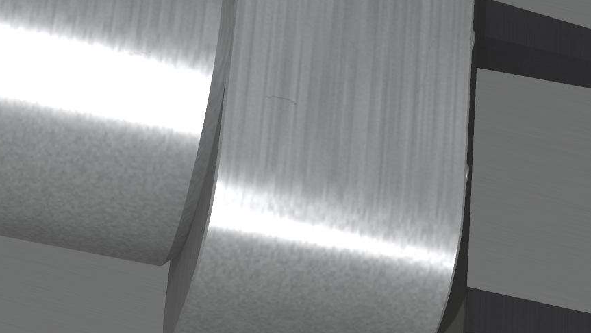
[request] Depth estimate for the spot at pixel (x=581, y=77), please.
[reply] 626 millimetres
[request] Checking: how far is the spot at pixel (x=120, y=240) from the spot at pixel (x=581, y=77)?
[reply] 111 millimetres
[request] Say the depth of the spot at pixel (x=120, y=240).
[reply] 577 millimetres
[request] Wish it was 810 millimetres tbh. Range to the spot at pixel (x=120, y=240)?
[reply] 577 millimetres
